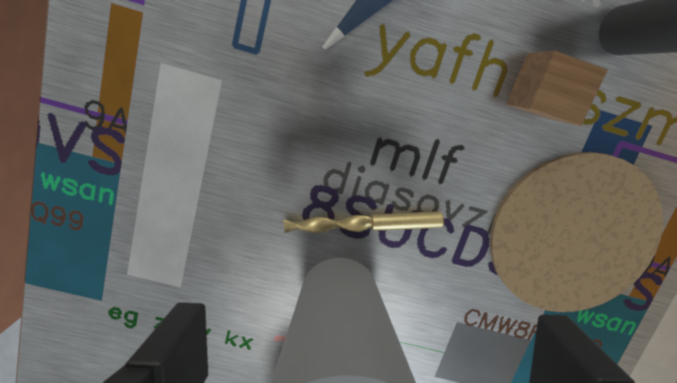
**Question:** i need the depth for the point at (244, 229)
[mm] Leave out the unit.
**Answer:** 242

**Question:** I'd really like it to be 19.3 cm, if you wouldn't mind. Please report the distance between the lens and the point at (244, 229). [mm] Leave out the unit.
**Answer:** 242

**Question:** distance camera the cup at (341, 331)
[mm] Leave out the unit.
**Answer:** 166

